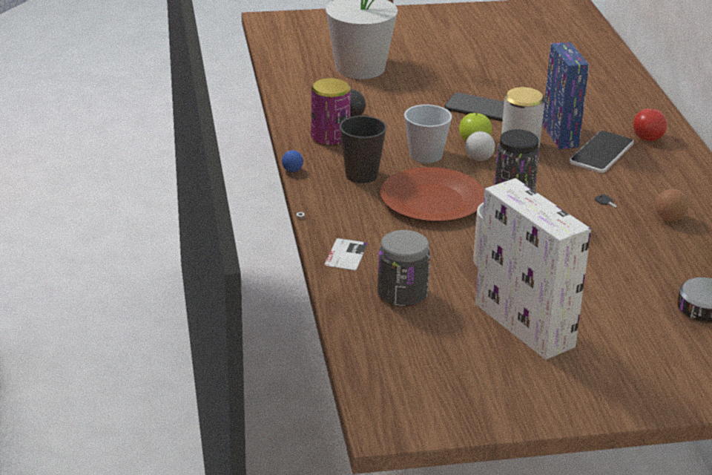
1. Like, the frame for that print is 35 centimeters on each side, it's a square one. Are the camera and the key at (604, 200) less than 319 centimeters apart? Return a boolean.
true
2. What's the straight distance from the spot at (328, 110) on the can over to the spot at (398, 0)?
249 centimeters
